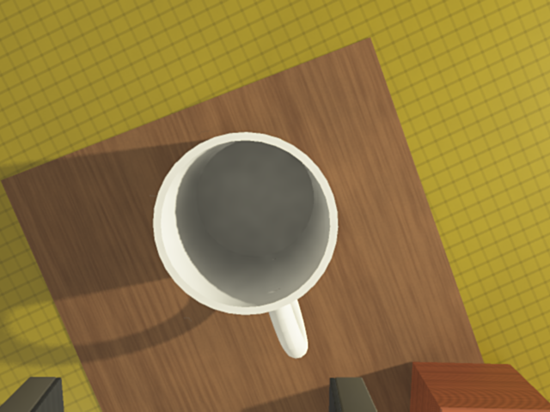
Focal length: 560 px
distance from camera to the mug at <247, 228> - 31.5 cm
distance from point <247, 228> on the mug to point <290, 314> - 8.8 cm
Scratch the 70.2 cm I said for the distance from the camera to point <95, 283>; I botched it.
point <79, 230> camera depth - 32 cm
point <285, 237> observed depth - 31.6 cm
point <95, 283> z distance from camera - 32.4 cm
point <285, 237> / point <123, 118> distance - 11.3 cm
